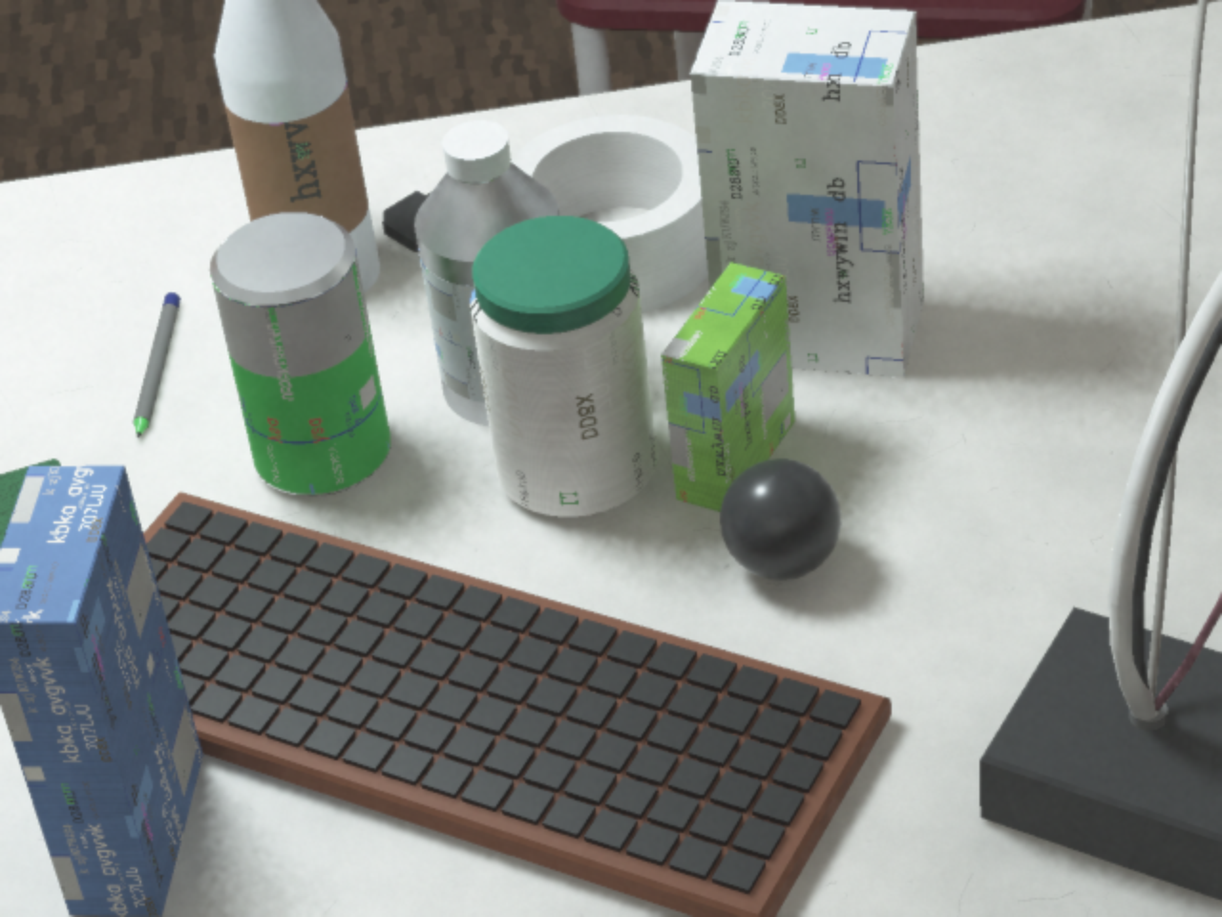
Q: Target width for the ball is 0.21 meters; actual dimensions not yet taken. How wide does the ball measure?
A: 0.05 meters.
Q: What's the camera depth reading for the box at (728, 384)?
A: 1.31 meters.
